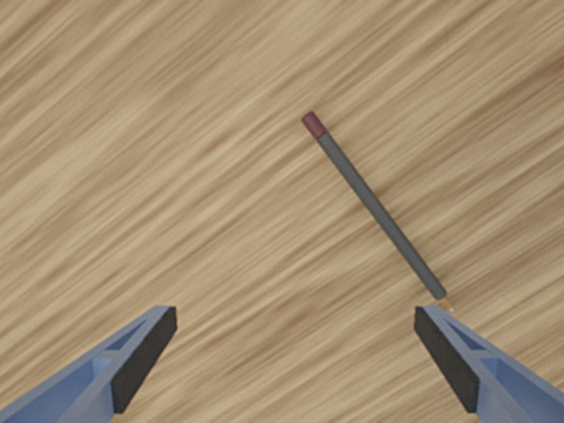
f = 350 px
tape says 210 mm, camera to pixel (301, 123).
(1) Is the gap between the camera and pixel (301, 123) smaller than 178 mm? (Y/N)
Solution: N.
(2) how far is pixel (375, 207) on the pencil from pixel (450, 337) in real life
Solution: 119 mm.
